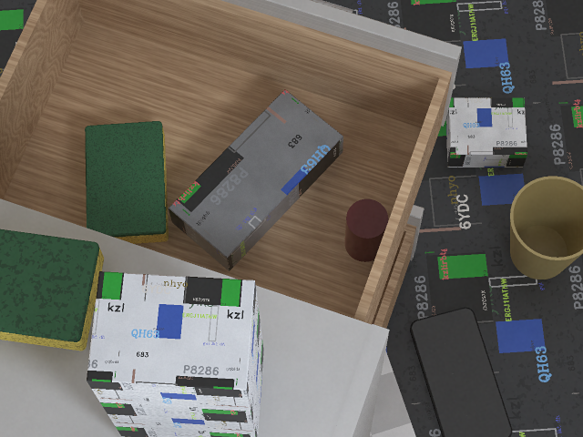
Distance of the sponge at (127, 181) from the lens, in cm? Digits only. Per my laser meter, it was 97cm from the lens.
97

